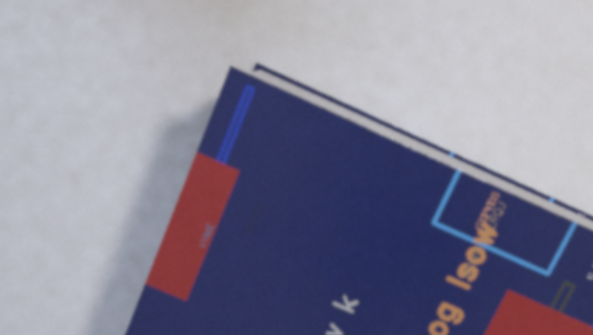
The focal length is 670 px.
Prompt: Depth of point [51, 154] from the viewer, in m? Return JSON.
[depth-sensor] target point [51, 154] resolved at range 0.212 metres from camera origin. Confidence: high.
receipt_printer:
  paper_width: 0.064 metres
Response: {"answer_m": 0.212}

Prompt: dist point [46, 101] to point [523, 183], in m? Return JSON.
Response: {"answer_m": 0.142}

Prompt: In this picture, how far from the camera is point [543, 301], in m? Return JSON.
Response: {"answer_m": 0.166}

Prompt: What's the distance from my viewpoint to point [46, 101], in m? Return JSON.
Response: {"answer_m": 0.209}

